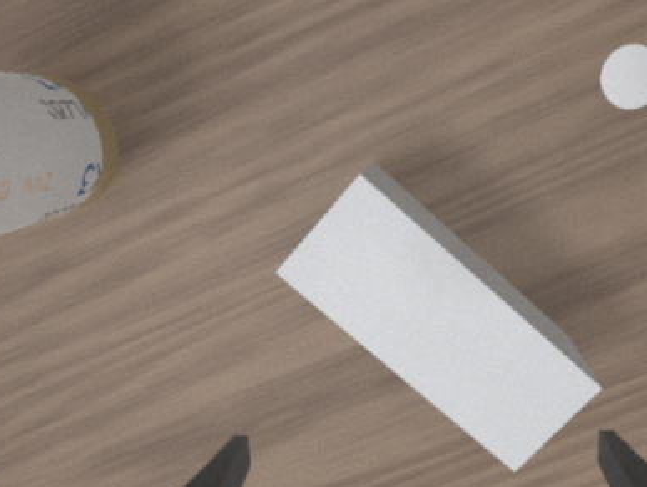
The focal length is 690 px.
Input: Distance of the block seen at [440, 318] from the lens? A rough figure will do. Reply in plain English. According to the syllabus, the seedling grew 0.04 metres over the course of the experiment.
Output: The distance from the camera to the block seen at [440, 318] is 0.23 metres.
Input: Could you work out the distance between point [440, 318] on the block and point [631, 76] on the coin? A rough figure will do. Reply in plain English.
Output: Point [440, 318] on the block and point [631, 76] on the coin are 0.12 metres apart.
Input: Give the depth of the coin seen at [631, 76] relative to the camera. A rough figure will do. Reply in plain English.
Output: The coin seen at [631, 76] is at a depth of 0.26 metres.
